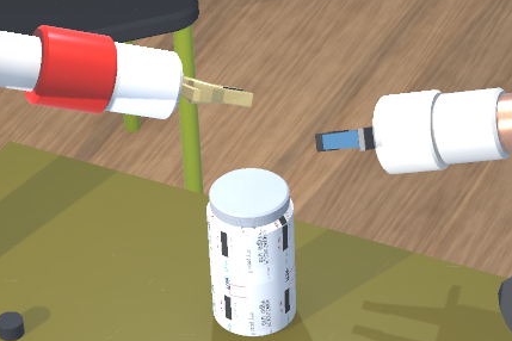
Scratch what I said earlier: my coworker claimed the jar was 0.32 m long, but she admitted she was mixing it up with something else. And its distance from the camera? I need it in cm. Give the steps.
Physical span ≈ 15.7 cm
Edges: (248, 168), (255, 335)
Span in the image = √((255 − 248)² + (335 − 168)²) = 167 px
Focal length ≈ 1830 px
Depth = focal length × physical span / span in the image = 1830 × 15.7 / 167 = 172.0 cm
